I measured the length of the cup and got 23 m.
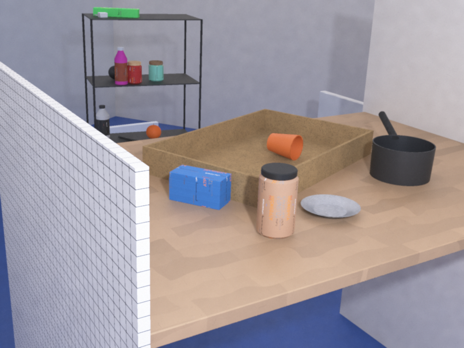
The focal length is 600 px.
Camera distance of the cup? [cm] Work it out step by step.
23 m can't be right, so I'll go by the picture.
Physical size ≈ 10.7 cm
Opposite edges: (267, 145), (302, 148)
Size in pixels = sqrt((302 - 267)^2 + (148 - 145)^2) = 35 px
Distance = focal length * physical size / size in pixels = 600 * 10.7 / 35 = 183.4 cm
